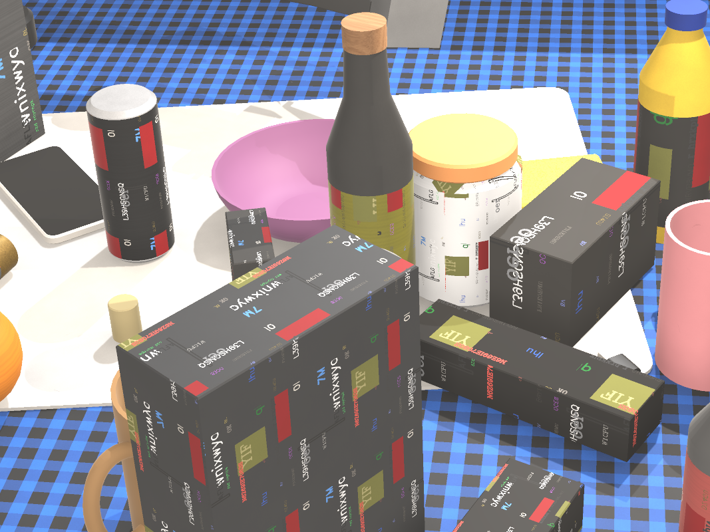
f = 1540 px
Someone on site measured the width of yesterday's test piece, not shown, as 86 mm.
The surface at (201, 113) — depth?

1411 mm

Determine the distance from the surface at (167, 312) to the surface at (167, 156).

239 mm

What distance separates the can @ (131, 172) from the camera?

1155 mm

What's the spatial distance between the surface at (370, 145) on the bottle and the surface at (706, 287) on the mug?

240 mm

